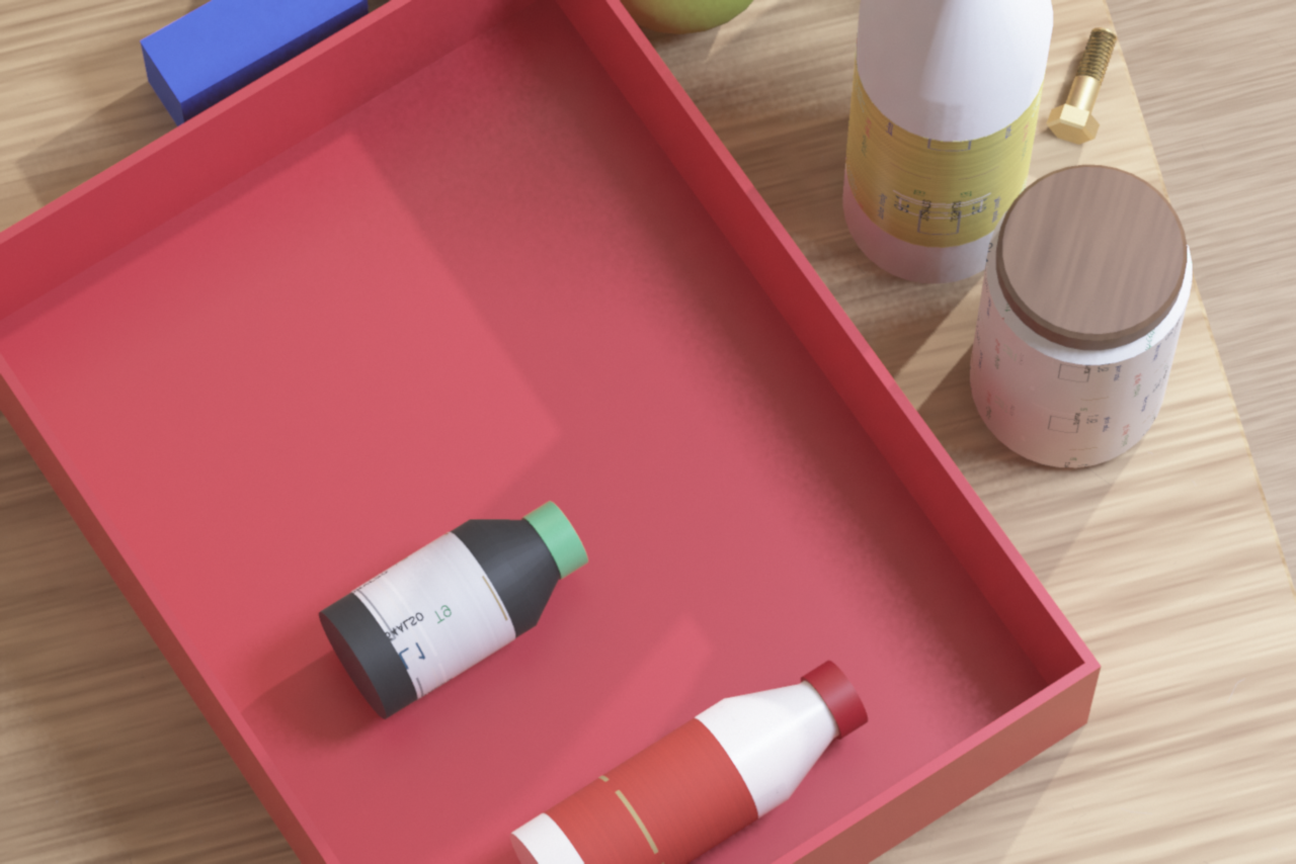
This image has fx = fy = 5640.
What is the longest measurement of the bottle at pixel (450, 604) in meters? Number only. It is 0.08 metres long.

0.08

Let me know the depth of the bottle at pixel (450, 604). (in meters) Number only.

1.67

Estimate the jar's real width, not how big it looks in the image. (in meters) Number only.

0.06

